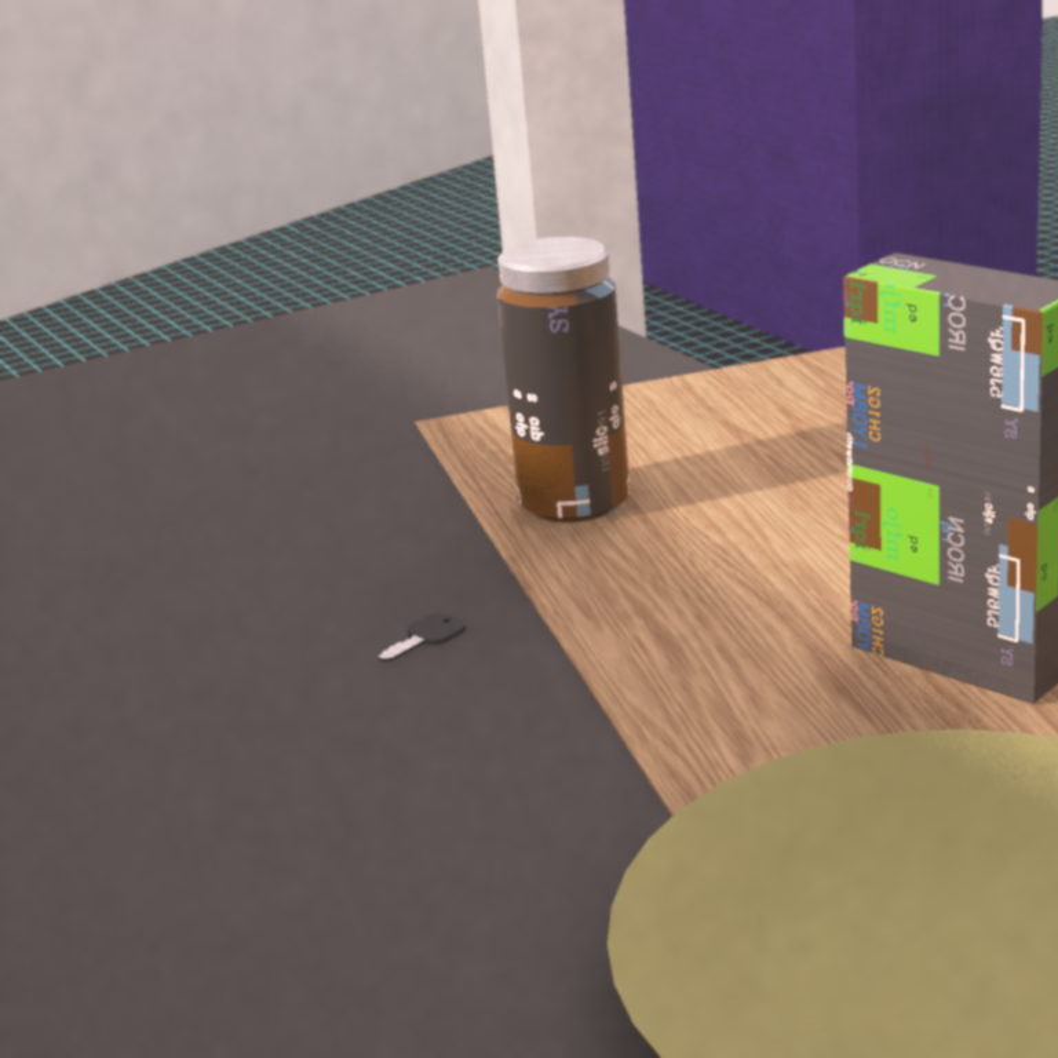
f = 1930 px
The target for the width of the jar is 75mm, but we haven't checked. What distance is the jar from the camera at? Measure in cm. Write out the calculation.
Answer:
Real size ≈ 6.0 cm
Edges: (506, 385), (621, 374)
Size in pixels = √((621 - 506)² + (385 - 374)²) = 116 px
Distance from the camera = focal length × real size / size in pixels = 1930 × 6.0 / 116 = 99.8 cm
